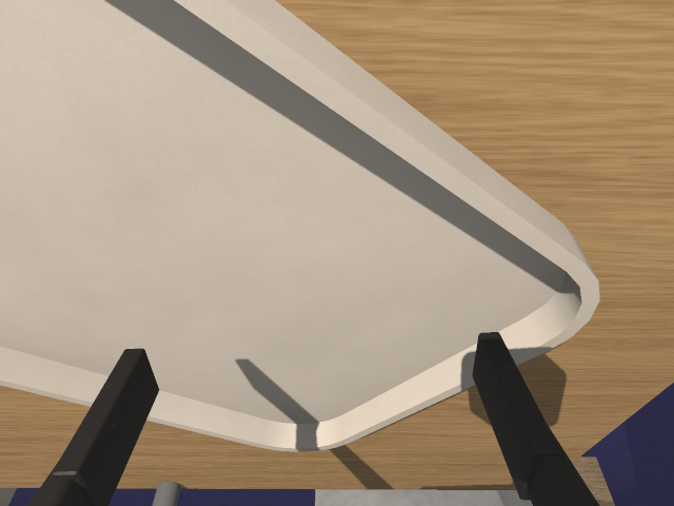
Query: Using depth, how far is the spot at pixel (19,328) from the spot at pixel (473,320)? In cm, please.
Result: 18.3 cm
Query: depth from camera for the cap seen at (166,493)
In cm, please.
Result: 33.3 cm
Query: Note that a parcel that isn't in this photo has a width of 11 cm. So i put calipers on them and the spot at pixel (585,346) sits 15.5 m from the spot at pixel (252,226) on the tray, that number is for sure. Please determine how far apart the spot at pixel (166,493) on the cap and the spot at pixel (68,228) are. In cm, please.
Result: 28.5 cm
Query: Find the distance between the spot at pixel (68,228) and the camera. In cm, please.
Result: 13.2 cm
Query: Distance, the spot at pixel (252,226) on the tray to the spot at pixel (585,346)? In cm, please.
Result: That 15.5 m doesn't fit this picture. I'd estimate 15.5 cm.
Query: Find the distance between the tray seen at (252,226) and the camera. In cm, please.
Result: 13.1 cm
